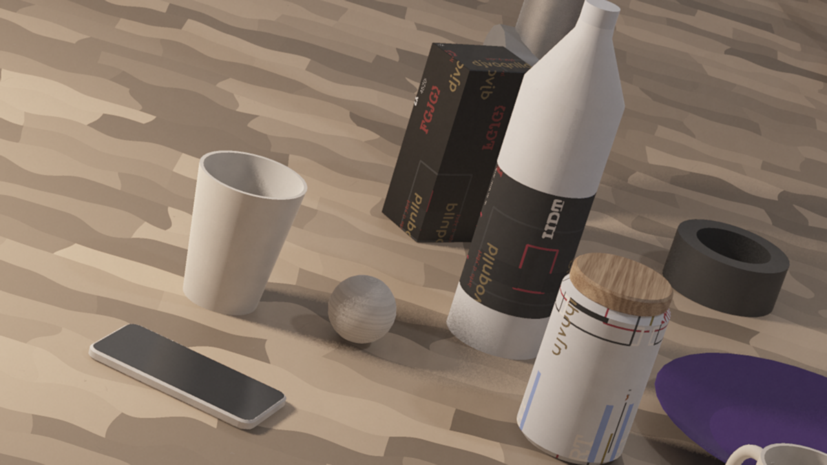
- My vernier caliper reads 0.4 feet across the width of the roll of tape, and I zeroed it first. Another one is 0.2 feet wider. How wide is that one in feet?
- 0.6 feet
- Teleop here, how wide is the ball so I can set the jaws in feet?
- roughly 0.2 feet
